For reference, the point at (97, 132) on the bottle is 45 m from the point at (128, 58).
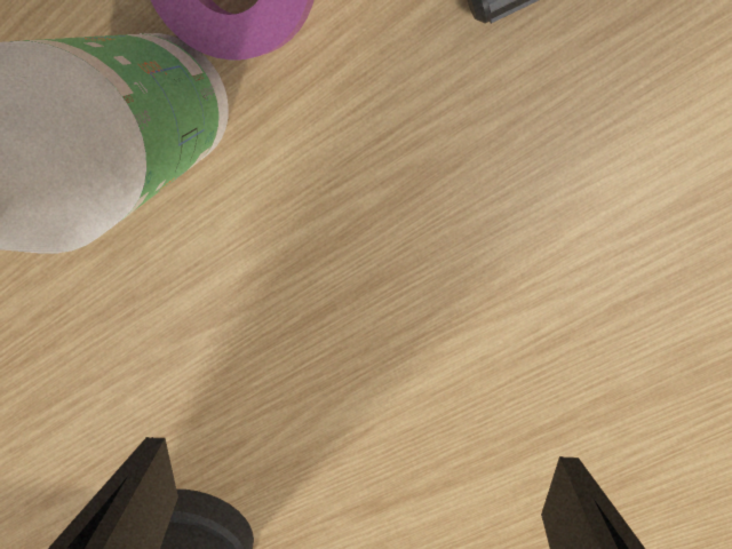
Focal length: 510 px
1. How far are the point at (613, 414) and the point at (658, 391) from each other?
Somewhere around 28 mm.
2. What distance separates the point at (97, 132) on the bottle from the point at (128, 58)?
45 m can't be right. It looks like about 45 mm.
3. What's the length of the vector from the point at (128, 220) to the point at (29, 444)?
About 182 mm, straight-line.
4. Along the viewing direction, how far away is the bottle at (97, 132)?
It's 131 mm away.
